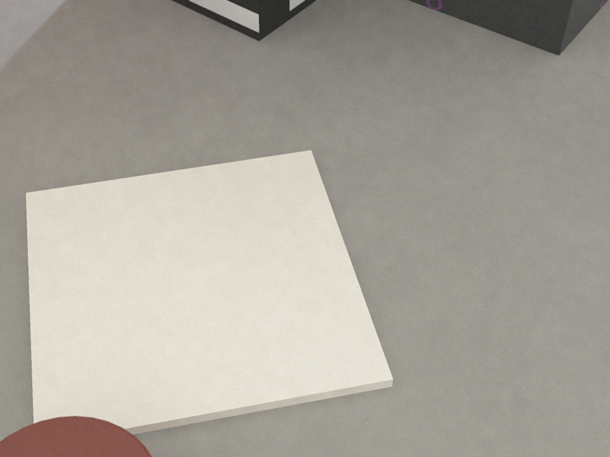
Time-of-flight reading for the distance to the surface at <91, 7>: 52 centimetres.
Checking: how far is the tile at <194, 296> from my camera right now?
36.9 centimetres

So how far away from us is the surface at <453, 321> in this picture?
36.8 centimetres

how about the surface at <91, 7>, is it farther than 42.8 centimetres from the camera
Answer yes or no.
yes

